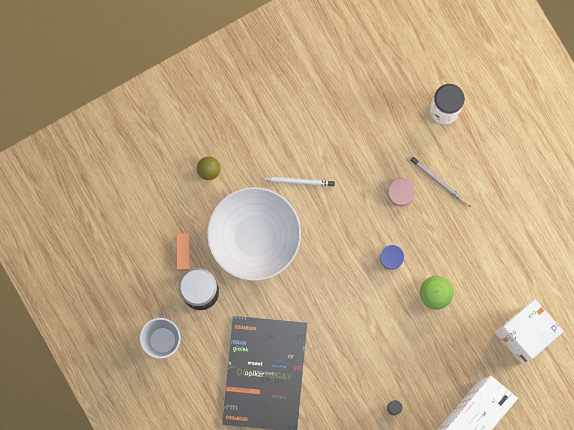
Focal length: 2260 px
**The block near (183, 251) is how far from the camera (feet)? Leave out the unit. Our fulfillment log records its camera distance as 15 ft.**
15

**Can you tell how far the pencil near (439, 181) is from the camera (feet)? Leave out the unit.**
15

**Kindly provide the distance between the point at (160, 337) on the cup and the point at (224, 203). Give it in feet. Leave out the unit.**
1

